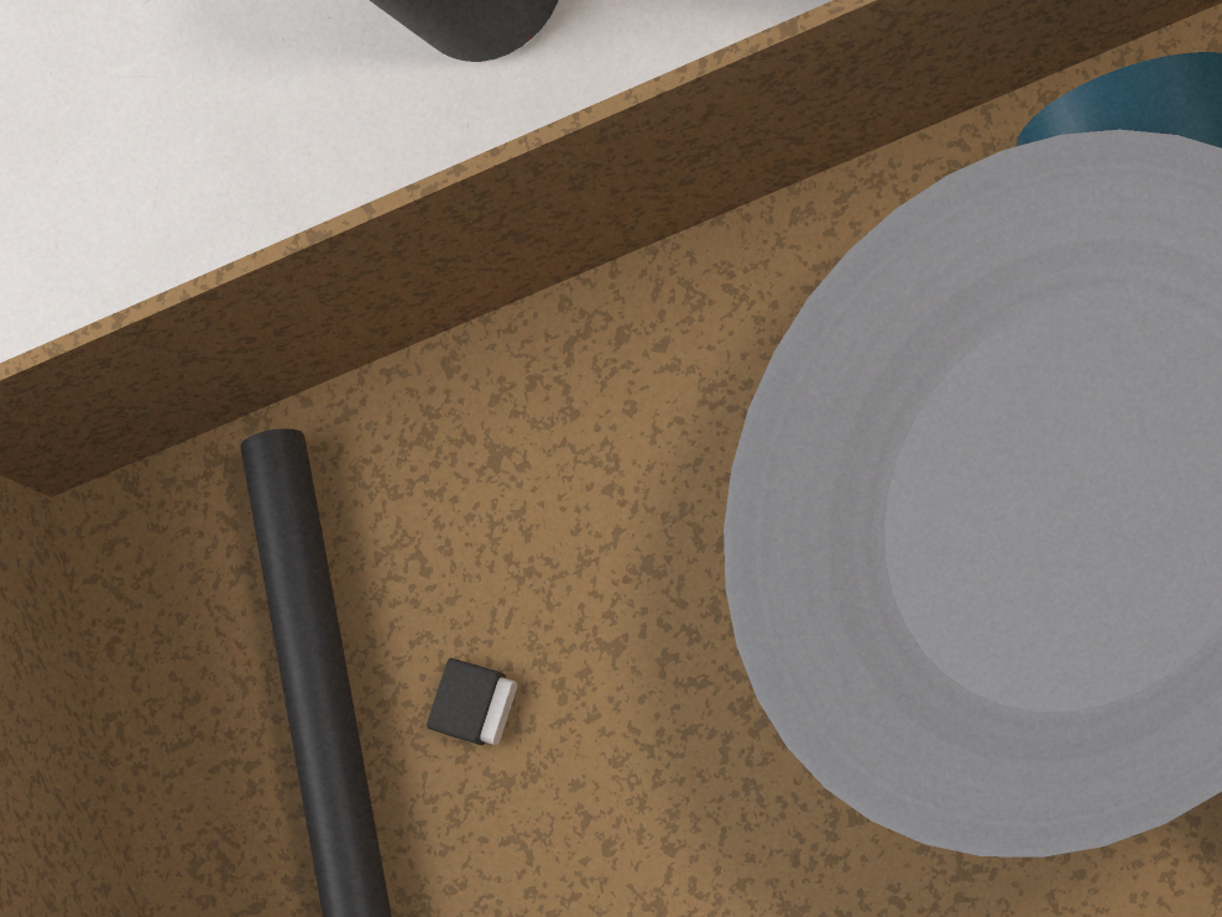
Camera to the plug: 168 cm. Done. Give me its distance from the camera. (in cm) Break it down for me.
Depth = 168.0 cm (your figure)
There's nothing to calculate: the depth is 168.0 cm.
